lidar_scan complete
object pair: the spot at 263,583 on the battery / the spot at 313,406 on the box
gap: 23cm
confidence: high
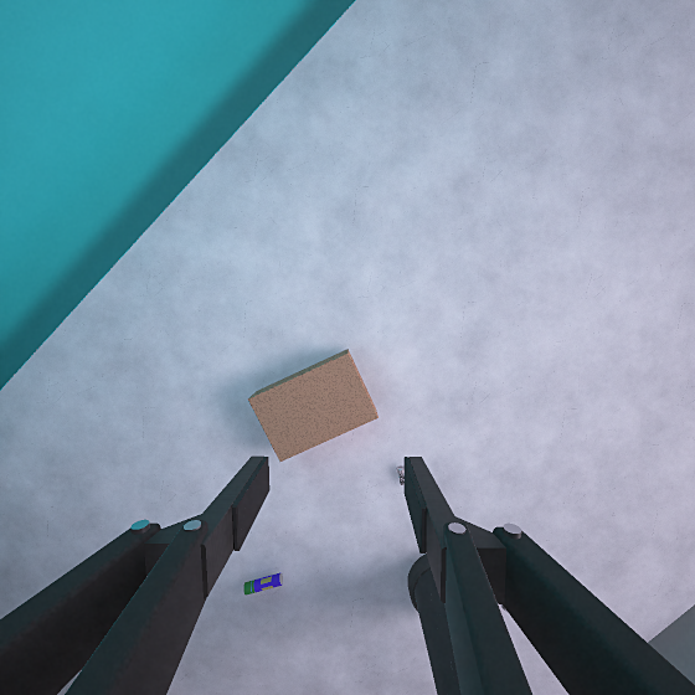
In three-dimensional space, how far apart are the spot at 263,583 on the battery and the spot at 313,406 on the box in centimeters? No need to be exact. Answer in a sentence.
A straight line from the spot at 263,583 on the battery to the spot at 313,406 on the box would be 23cm long.
